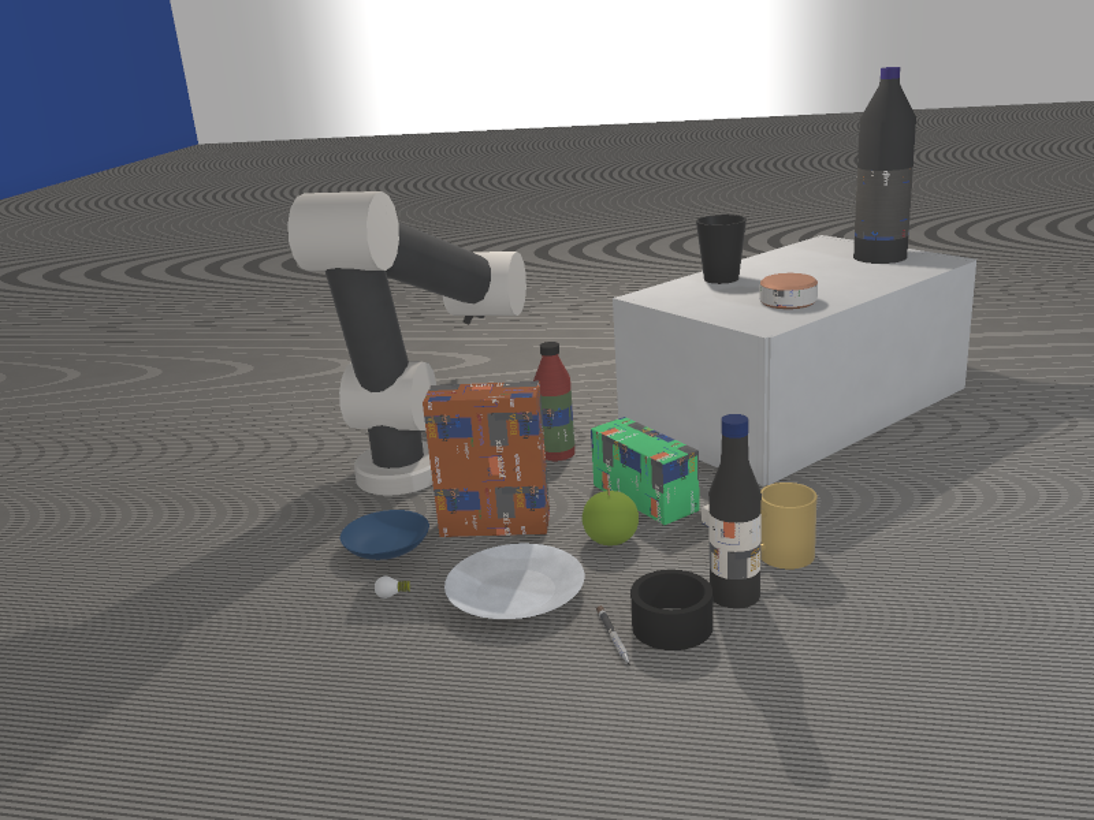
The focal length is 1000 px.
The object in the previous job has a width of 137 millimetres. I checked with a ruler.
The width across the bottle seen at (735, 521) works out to 58 millimetres.
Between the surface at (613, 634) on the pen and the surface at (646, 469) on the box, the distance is 302 millimetres.
